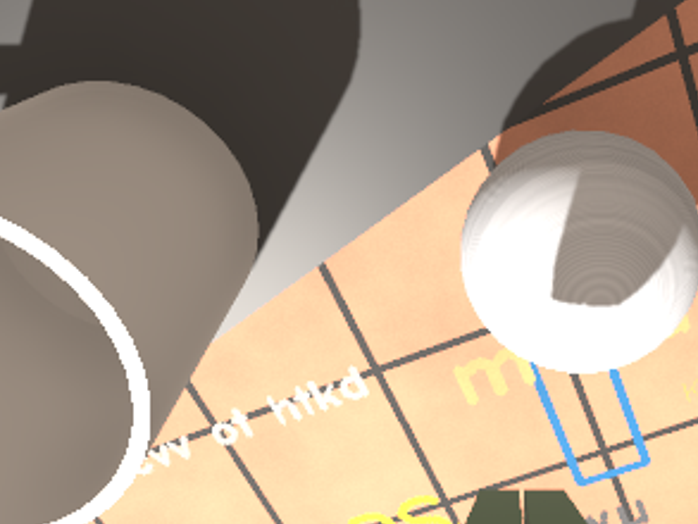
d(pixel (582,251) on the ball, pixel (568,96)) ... 5.8 cm
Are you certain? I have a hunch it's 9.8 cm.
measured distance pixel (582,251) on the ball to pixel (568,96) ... 5.8 cm
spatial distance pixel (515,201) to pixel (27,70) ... 12.7 cm
